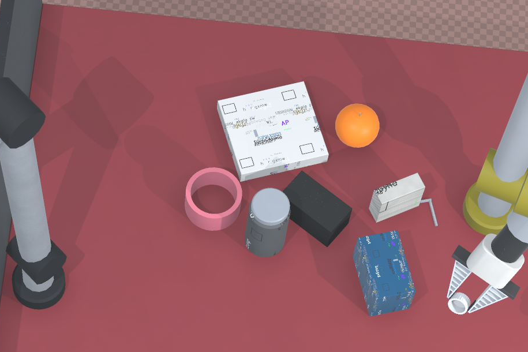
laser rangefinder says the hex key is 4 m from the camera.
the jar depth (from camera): 3.8 m
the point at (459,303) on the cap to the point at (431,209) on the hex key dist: 0.6 m
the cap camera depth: 3.5 m
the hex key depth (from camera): 4 m
